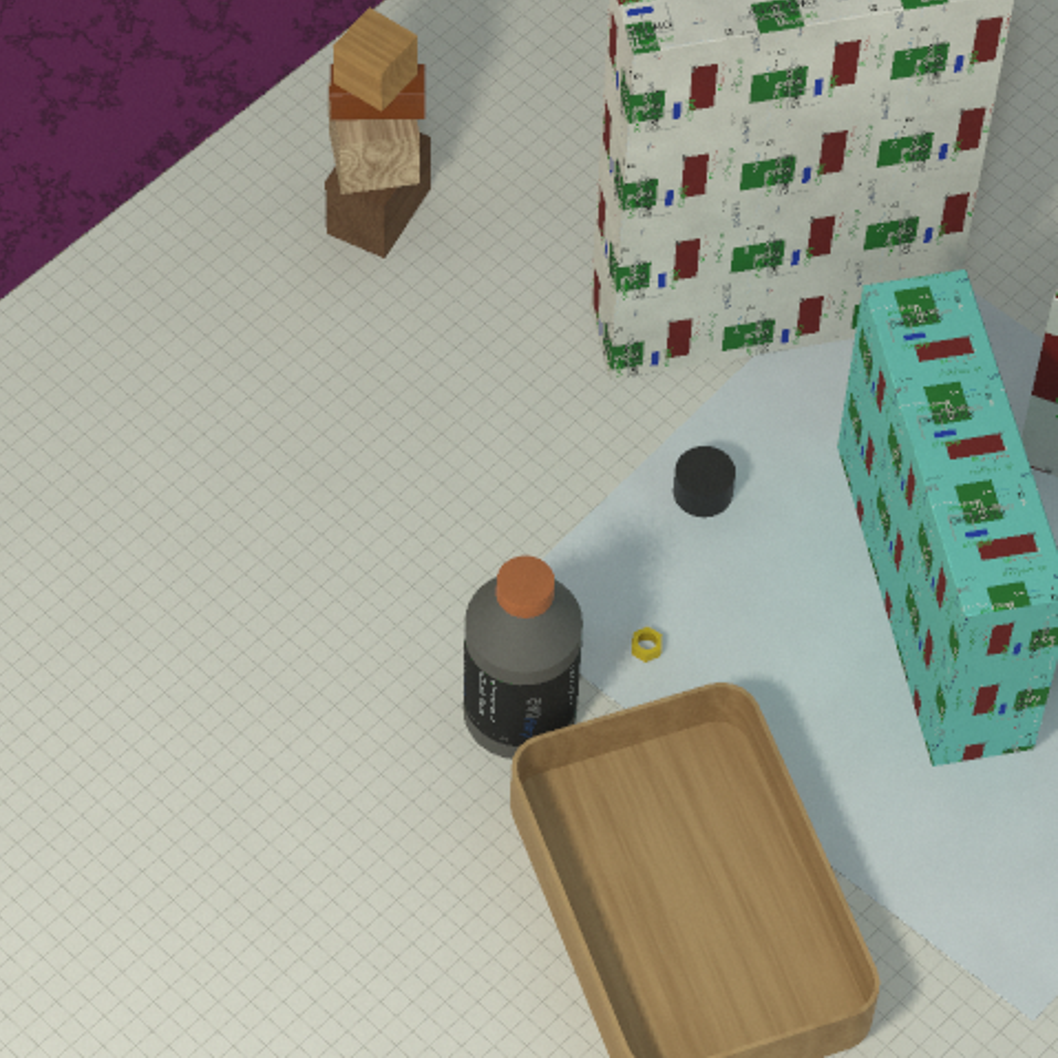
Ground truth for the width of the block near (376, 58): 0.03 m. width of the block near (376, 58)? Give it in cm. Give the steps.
Physical size = 3.0 cm, as given
So the width is 3.0 cm.
